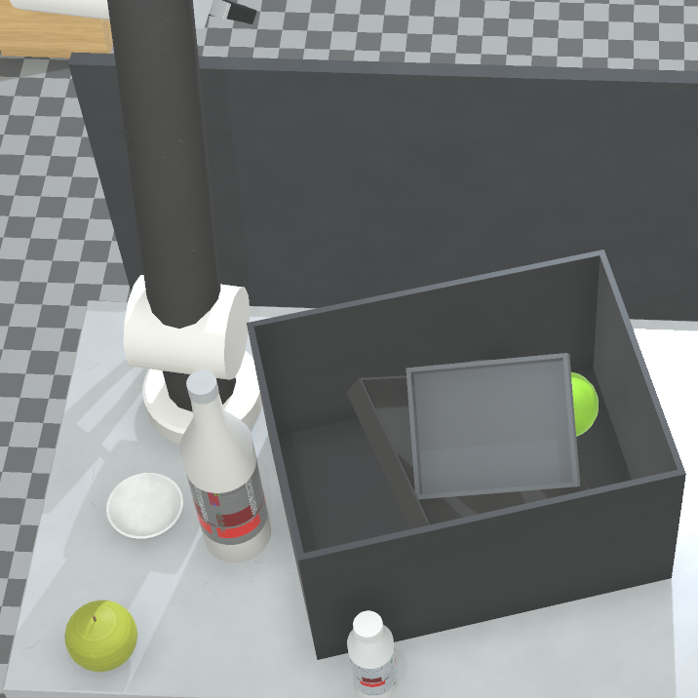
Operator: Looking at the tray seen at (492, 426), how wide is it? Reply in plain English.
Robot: My estimate is 0.6 ft.
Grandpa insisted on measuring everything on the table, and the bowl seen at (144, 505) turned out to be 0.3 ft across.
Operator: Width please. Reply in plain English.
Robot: 0.3 ft wide.
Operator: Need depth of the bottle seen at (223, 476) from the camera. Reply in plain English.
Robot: It's 6.8 ft away.
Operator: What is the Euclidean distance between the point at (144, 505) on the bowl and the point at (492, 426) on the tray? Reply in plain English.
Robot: It comes to 1.6 ft.
